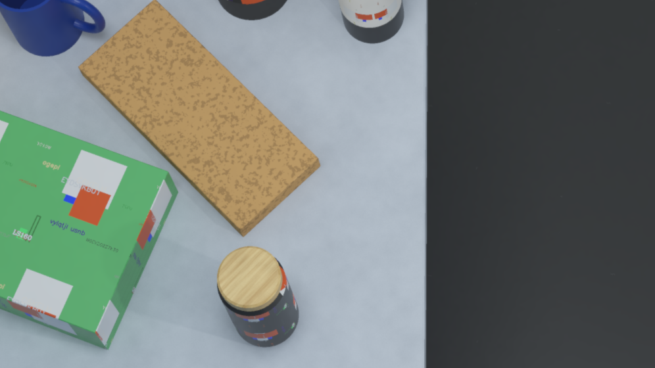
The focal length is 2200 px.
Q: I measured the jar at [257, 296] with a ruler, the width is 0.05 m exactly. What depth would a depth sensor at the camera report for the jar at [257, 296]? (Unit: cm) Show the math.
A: Real size ≈ 5.0 cm (from the question)
Edges: (226, 309), (289, 284)
Apparent size = √((289 − 226)² + (309 − 284)²) = 68 px
Distance from the camera = focal length × real size ÷ apparent size = 2200 × 5.0 ÷ 68 = 161.8 cm
